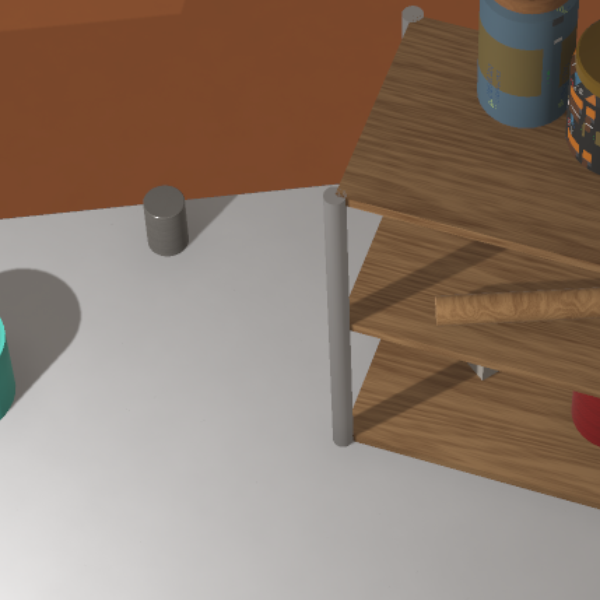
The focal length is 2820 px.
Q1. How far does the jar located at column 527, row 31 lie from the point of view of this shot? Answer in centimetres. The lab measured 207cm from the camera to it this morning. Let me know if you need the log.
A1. 207 centimeters.

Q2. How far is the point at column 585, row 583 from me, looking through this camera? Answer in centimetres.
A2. 233 centimeters.

